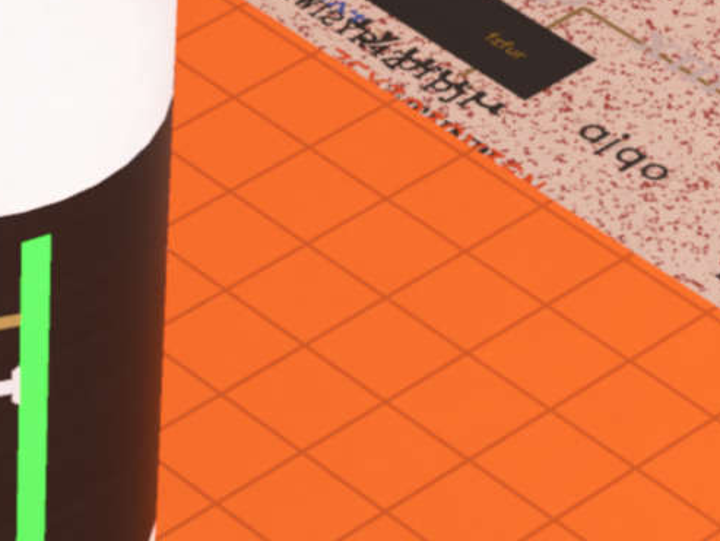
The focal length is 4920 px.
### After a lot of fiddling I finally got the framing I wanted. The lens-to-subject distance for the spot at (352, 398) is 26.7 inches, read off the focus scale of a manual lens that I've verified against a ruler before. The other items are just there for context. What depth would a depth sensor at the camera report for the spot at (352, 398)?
26.7 inches

